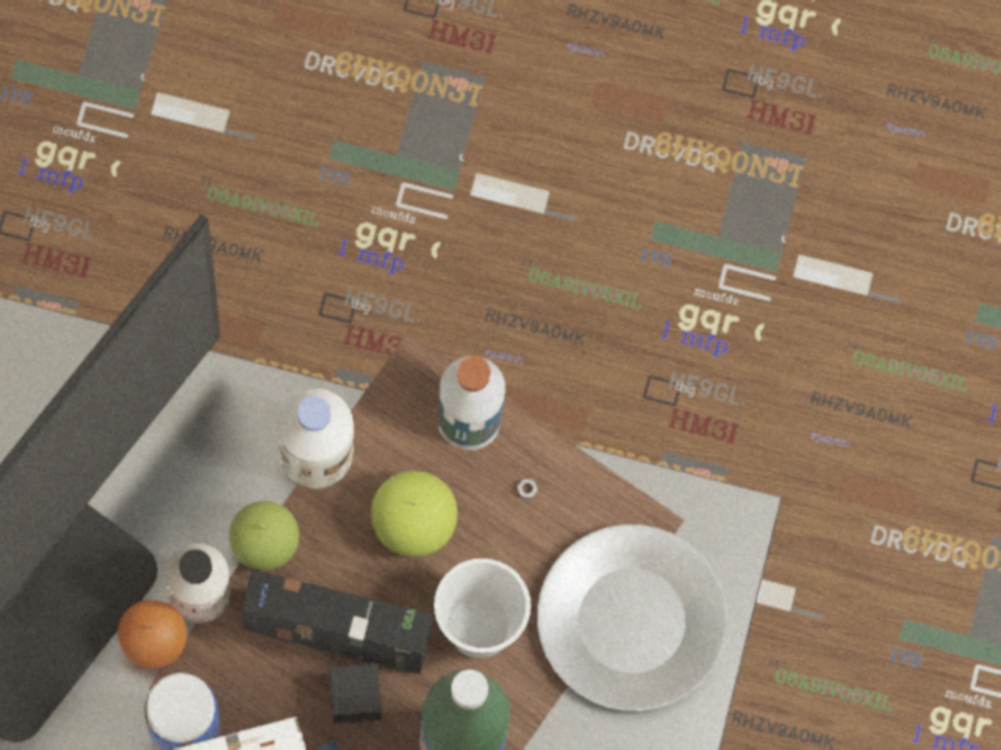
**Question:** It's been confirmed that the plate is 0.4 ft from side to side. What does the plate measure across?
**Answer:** 0.4 ft.

